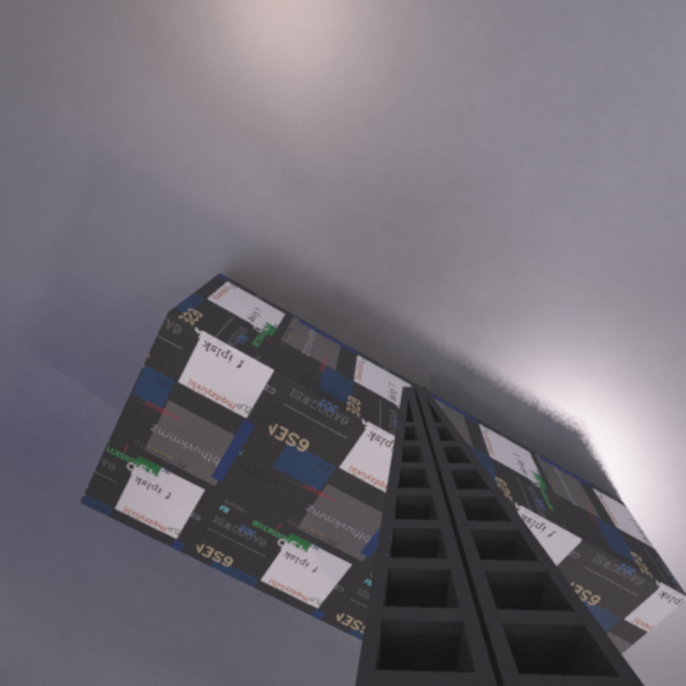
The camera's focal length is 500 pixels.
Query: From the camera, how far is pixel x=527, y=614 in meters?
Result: 0.079
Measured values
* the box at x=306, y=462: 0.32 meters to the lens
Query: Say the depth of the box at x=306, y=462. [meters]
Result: 0.32
